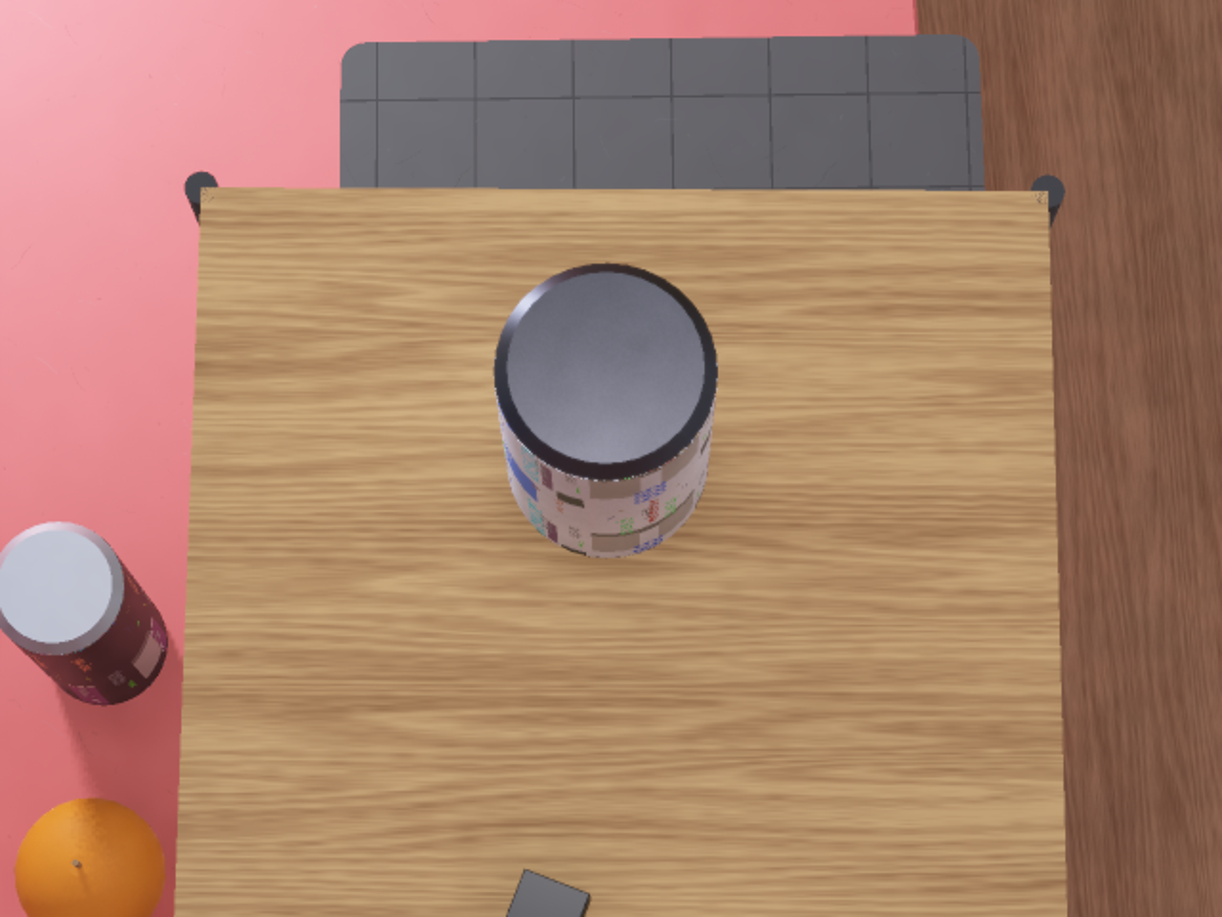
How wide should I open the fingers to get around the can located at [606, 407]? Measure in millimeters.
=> The width across the can located at [606, 407] works out to 63 millimetres.
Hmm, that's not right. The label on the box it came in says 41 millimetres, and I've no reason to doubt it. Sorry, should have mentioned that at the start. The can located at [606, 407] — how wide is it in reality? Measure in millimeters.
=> The width of the can located at [606, 407] is 41 millimetres.
